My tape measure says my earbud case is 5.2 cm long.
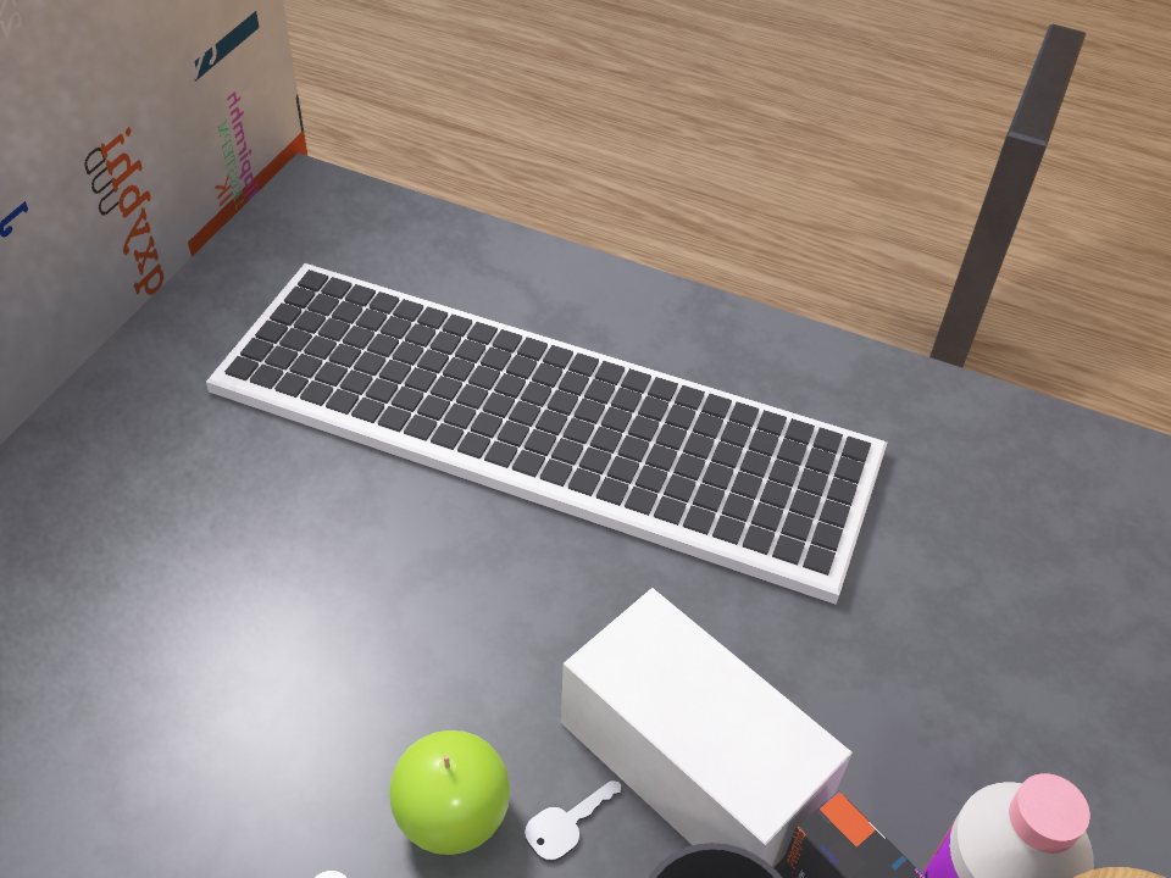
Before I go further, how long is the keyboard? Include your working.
Depth: about 82.0 cm
Edge pixels: (256, 321), (861, 523)
Size in pixels = sqrt((861 - 256)^2 + (523 - 321)^2) = 638 px
Focal length: about 1250 px
Actual size = depth * size in pixels / focal length = 82.0 * 638 / 1250 = 41.9 cm
